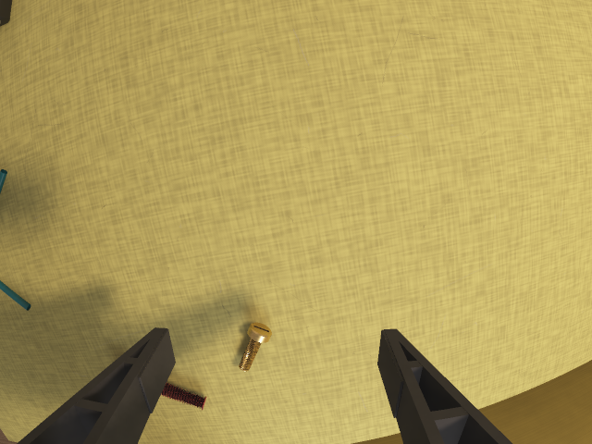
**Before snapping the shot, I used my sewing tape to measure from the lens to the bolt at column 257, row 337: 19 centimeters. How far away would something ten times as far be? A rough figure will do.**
190 centimeters

